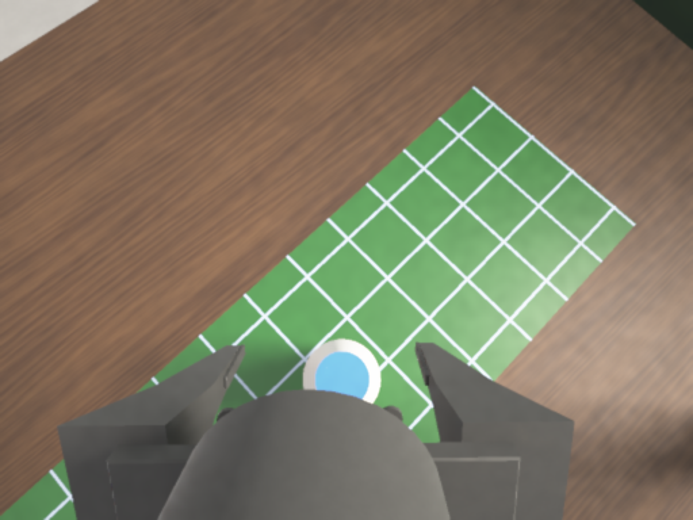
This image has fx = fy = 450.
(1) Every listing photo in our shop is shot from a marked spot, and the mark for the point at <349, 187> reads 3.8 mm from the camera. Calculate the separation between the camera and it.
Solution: I think there's been a mix-up: it looks like 421 mm, not 3.8 mm.
